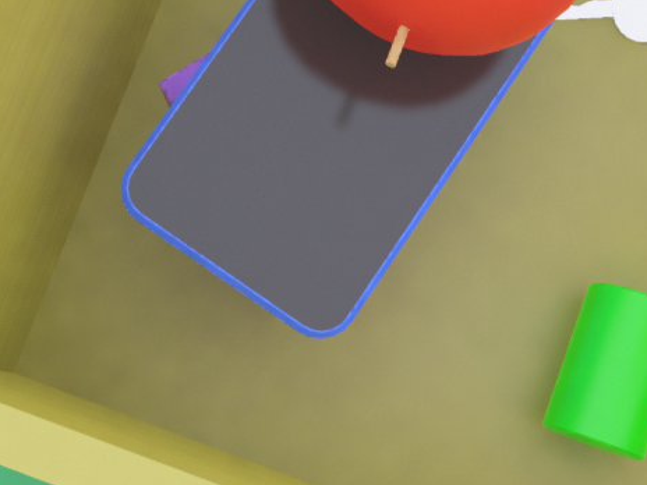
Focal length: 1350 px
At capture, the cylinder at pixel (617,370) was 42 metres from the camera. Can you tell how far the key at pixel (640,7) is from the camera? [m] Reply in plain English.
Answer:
About 0.45 metres.
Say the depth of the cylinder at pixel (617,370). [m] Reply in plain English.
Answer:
I think there's been a mix-up: it looks like 0.41 metres, not 42 metres.
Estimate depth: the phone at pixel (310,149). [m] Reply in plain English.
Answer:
Maybe 0.37 metres.
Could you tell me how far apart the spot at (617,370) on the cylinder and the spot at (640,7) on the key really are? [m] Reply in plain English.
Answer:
Estimated: 0.13 metres.
